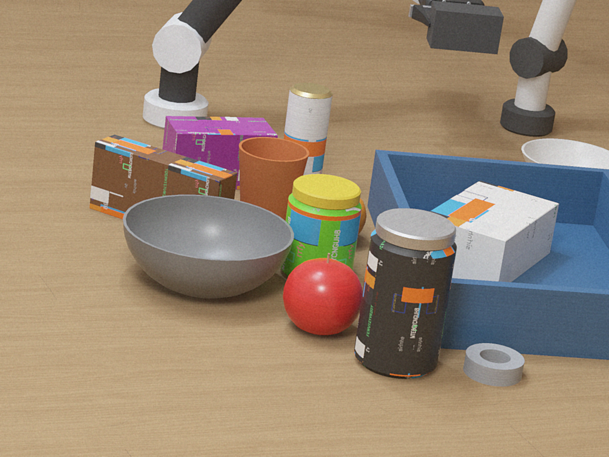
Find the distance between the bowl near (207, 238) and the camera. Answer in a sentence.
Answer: The distance from the camera to the bowl near (207, 238) is 202 cm.
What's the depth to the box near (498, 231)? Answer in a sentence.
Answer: Seen from the camera, the box near (498, 231) lies at a depth of 203 cm.
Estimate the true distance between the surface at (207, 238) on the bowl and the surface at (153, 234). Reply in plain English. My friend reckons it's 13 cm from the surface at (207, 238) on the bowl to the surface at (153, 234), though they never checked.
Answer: Straight-line distance, the surface at (207, 238) on the bowl to the surface at (153, 234): 6 cm.
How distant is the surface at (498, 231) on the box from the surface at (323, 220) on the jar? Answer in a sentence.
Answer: The Euclidean distance from the surface at (323, 220) on the jar to the surface at (498, 231) on the box measures 21 cm.
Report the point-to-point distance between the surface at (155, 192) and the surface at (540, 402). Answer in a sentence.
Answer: A string stretched from the surface at (155, 192) to the surface at (540, 402) would measure 54 cm.
